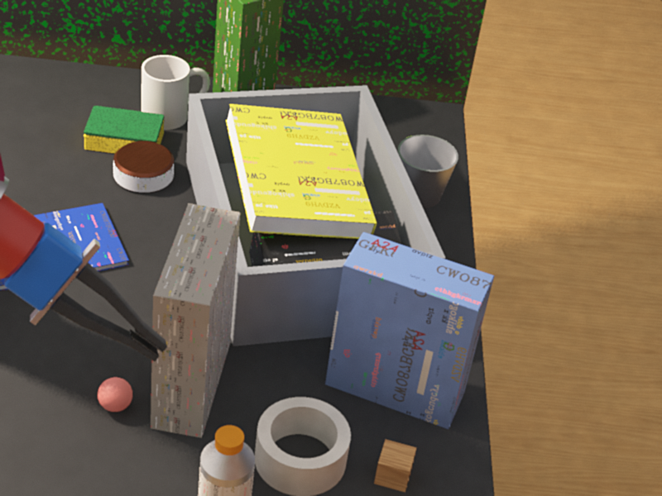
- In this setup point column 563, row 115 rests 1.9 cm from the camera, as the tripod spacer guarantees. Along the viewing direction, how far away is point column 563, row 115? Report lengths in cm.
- Roughly 353 cm. The 1.9 cm figure must have the wrong number or unit.
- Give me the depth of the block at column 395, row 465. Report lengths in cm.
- about 141 cm
